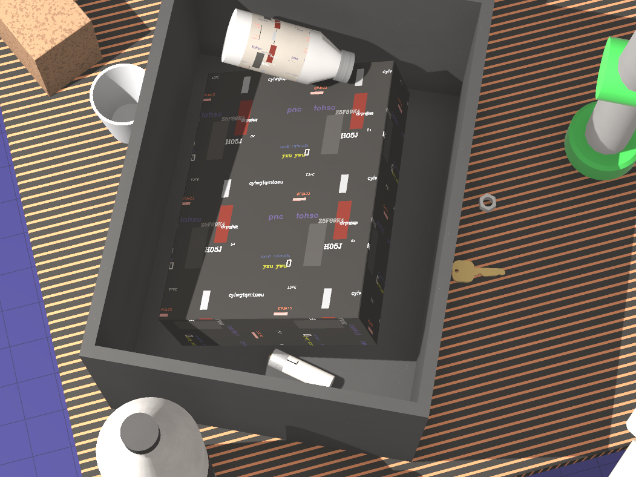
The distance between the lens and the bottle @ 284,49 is 1.42 m.
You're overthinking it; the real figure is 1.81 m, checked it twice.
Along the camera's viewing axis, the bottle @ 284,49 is 1.81 m out.
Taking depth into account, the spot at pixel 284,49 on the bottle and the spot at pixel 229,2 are 0.13 m apart.
